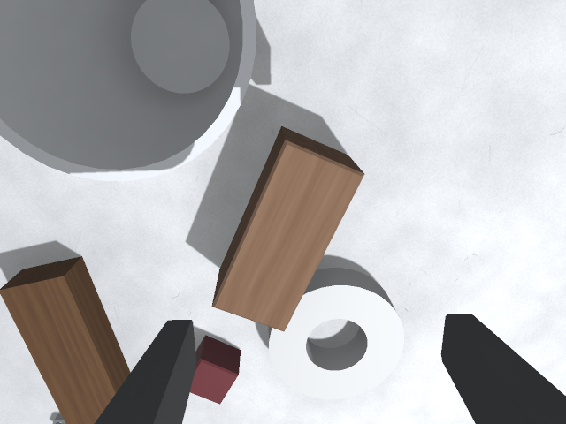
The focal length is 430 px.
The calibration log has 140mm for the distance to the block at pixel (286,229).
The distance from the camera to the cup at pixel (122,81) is 129mm.
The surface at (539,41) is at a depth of 152mm.
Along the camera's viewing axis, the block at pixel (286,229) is 140mm out.
